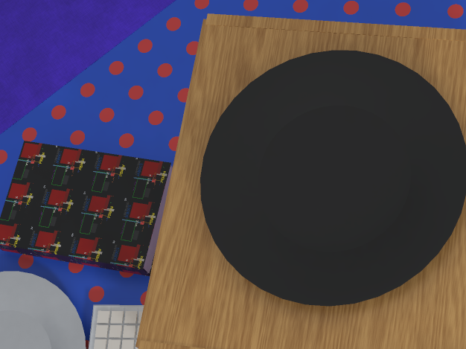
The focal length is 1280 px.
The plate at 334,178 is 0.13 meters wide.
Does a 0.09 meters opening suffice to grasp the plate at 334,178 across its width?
Nope
